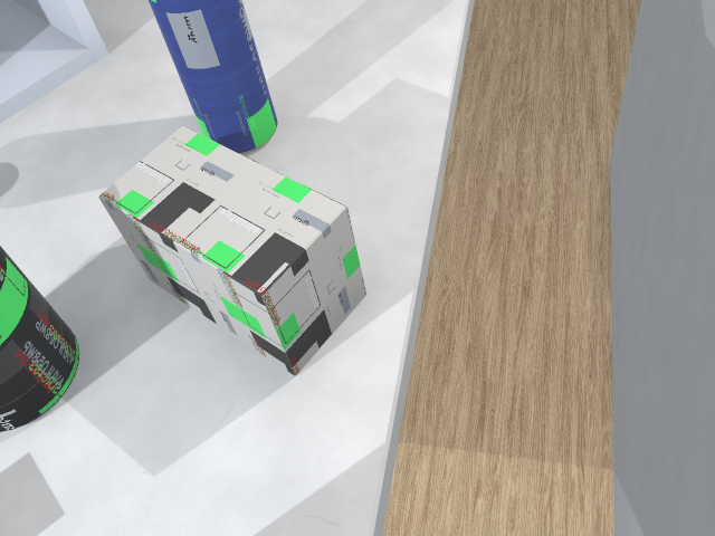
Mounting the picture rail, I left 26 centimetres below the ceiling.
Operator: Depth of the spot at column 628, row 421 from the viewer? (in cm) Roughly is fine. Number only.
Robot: 112
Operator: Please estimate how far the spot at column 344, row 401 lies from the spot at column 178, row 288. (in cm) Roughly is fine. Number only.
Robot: 12
